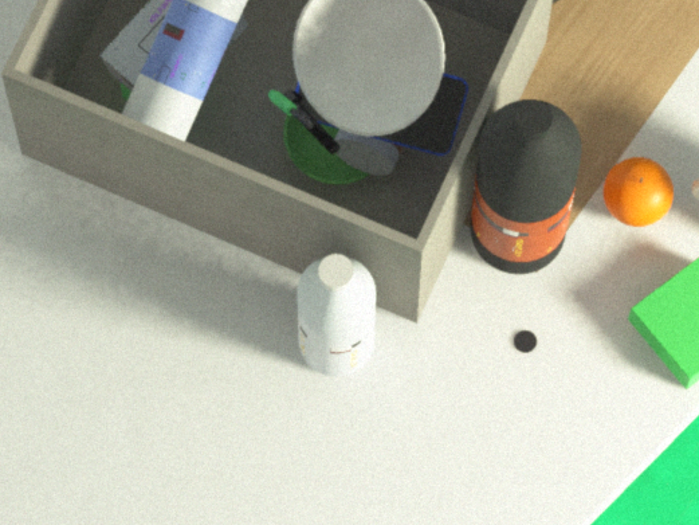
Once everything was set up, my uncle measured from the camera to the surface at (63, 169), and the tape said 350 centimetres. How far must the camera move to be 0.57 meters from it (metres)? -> 2.93
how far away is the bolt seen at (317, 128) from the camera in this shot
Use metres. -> 3.37
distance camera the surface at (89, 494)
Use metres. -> 3.42
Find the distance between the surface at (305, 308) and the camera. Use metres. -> 3.3
